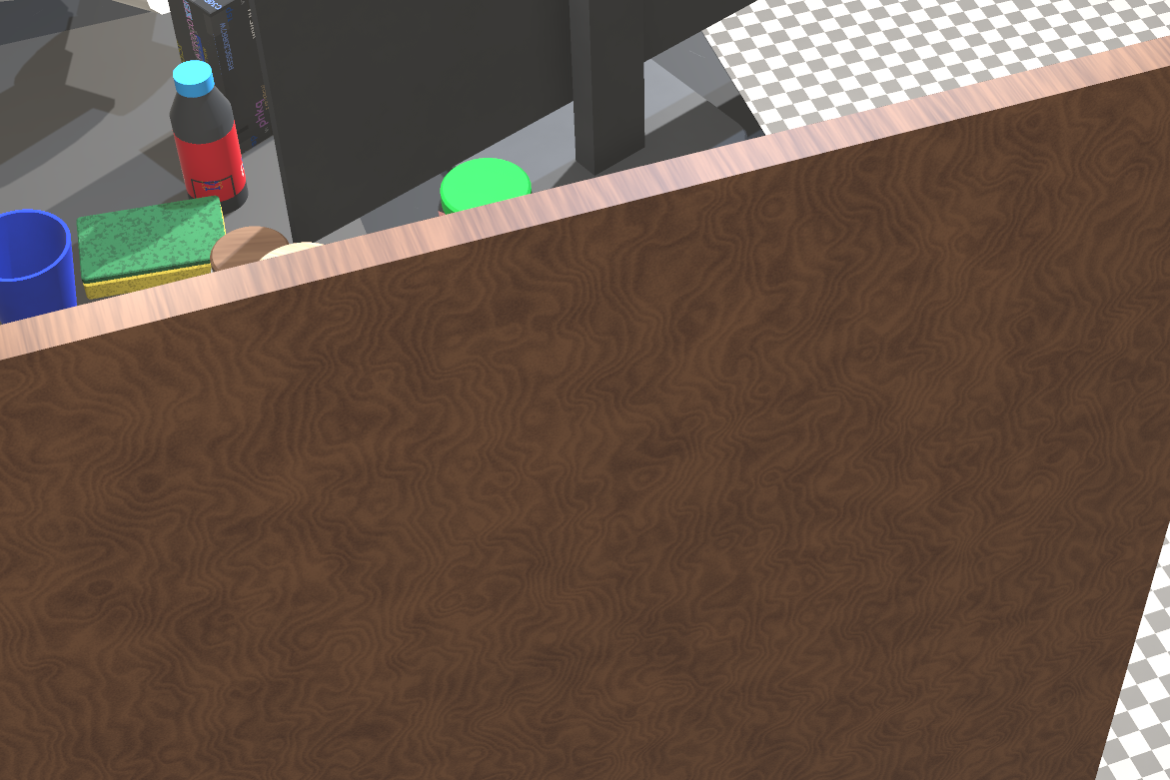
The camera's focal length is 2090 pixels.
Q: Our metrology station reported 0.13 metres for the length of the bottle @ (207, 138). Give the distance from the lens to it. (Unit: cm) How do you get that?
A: Real size ≈ 13.0 cm (as stated)
Opposite edges: (190, 61), (217, 194)
Size in the image = √((217 − 190)² + (194 − 61)²) = 136 px
Depth = focal length × real size / size in the image = 2090 × 13.0 / 136 = 199.8 cm
